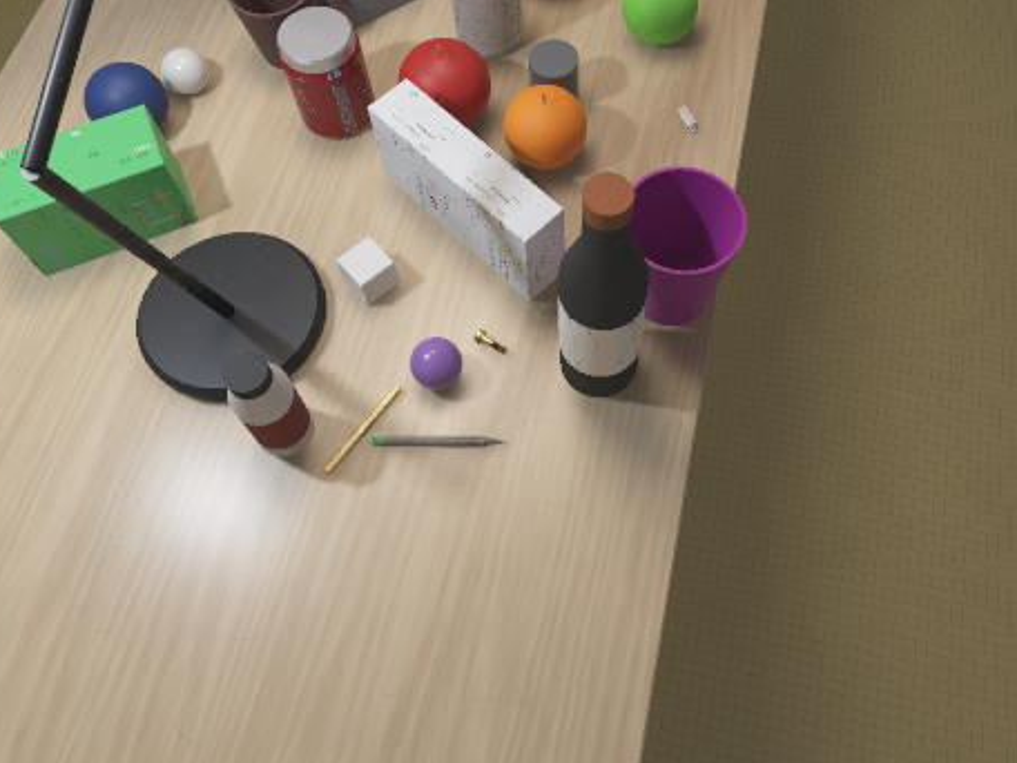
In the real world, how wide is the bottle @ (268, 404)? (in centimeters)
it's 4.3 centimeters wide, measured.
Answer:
4.3 centimeters
